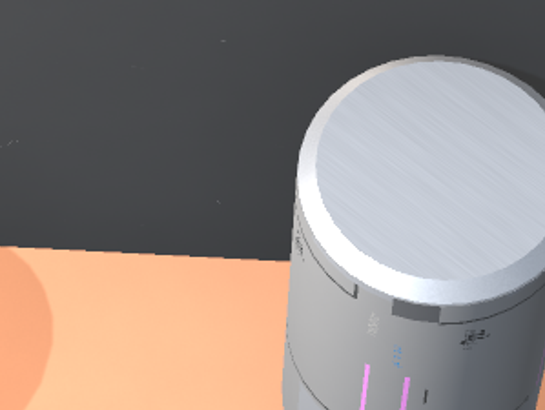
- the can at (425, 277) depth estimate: 75.9 centimeters.
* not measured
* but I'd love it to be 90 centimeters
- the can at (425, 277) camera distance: 75.9 centimeters.
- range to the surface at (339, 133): 77.7 centimeters.
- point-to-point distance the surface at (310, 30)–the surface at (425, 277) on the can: 7.4 centimeters.
